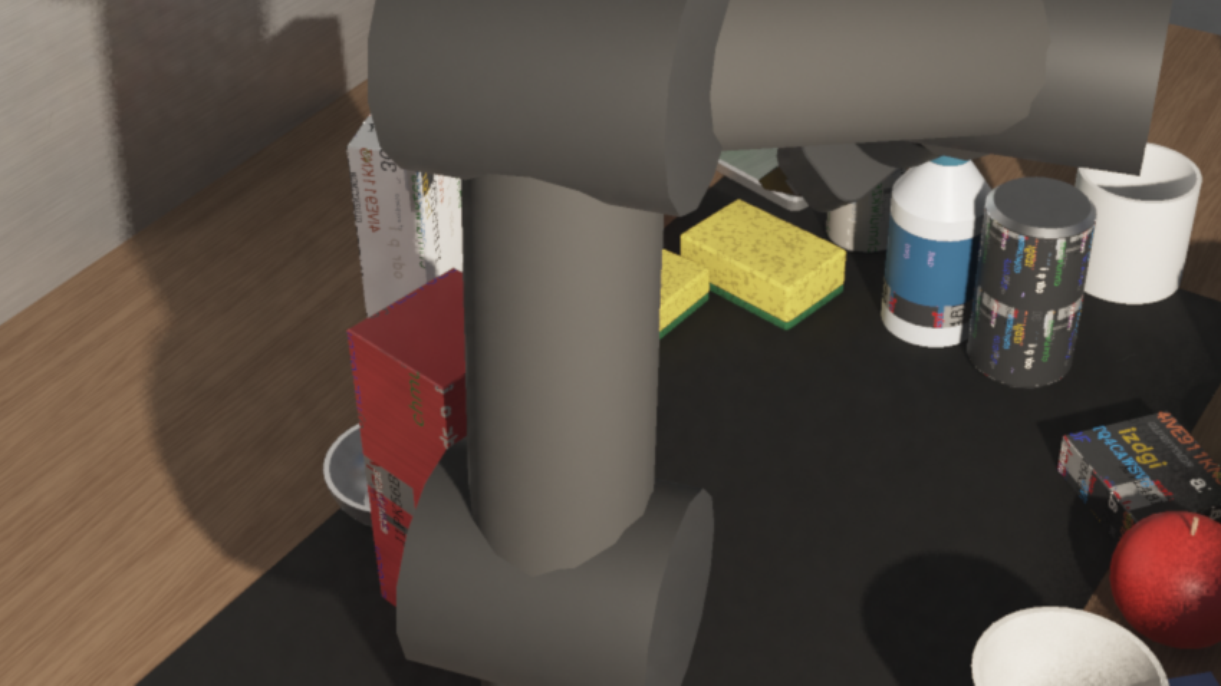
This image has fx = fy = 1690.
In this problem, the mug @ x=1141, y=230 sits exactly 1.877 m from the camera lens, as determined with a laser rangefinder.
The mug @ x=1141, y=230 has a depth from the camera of 1.877 m.
